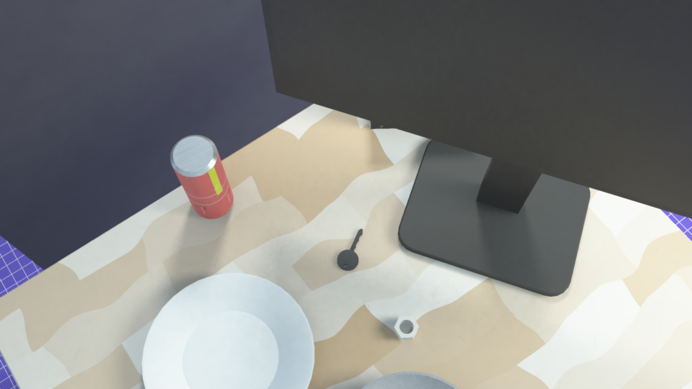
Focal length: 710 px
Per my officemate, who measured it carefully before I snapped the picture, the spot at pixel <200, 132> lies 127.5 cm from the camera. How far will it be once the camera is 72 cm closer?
55.5 cm.
